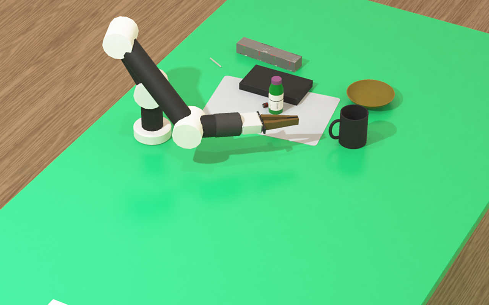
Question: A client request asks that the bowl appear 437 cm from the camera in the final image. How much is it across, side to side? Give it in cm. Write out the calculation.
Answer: Distance from the camera ≈ 447.3 cm
Edge pixels: (347, 93), (394, 93)
Size in the image = 394 - 347 = 47 px
Focal length ≈ 1480 px
Real size = distance from the camera · size in the image / focal length = 447.3 · 47 / 1480 = 14.2 cm
